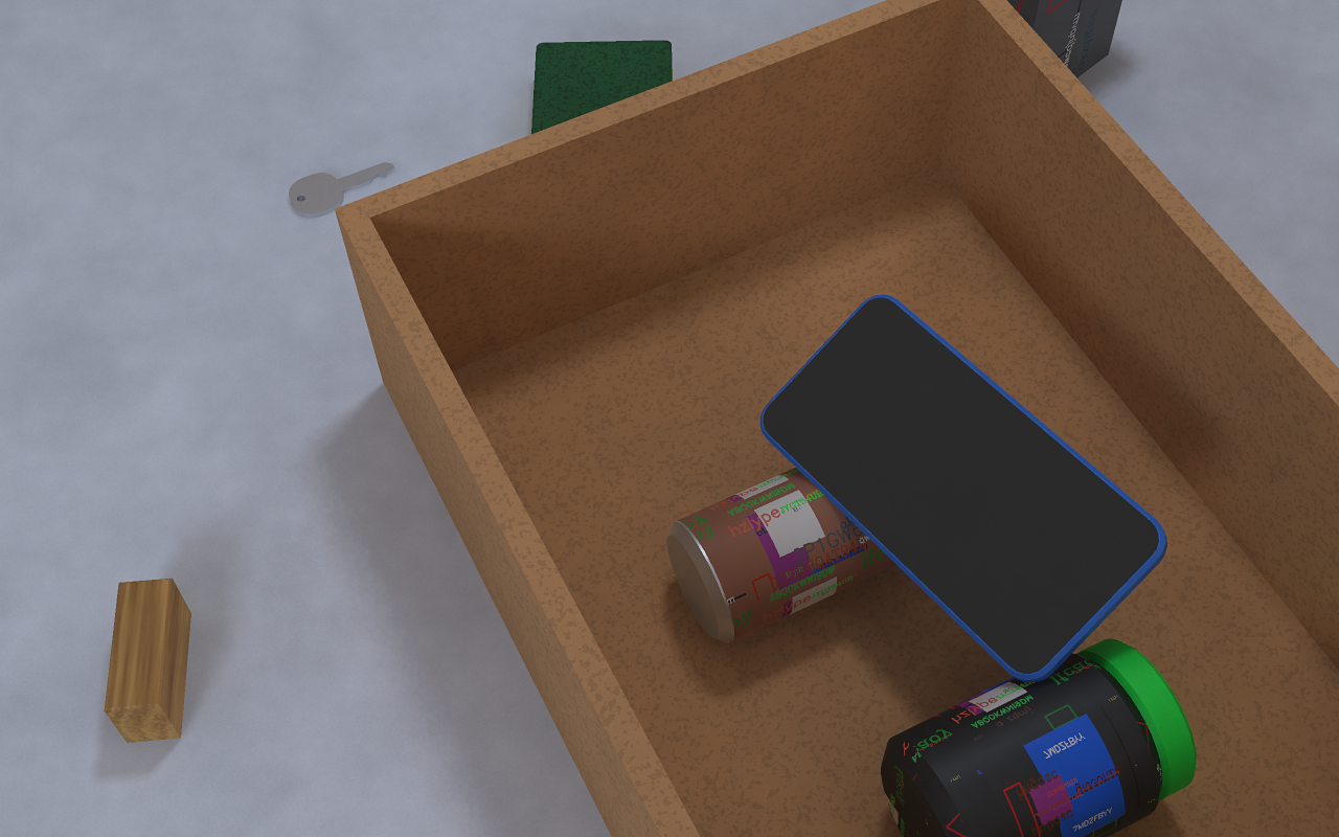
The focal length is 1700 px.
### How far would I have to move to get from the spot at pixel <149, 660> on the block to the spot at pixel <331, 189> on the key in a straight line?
Approximately 10.7 inches.

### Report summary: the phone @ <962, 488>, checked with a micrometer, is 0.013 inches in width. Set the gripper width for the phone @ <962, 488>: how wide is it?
Roughly 3 inches. The 0.013 inches figure must have the wrong number or unit.

